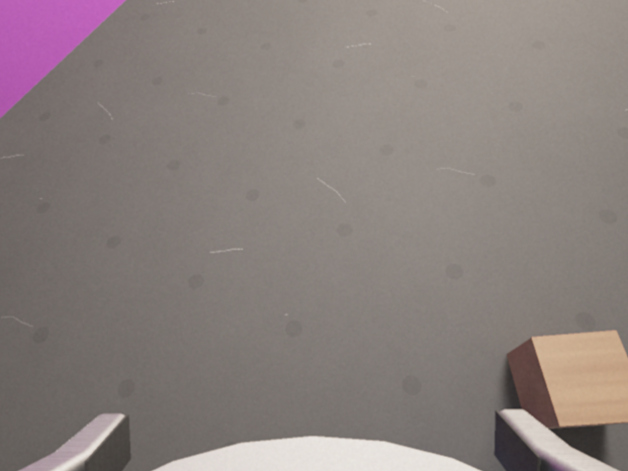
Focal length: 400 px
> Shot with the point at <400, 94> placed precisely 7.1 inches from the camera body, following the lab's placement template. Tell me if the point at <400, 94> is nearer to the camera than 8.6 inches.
yep
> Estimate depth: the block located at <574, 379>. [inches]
3.9
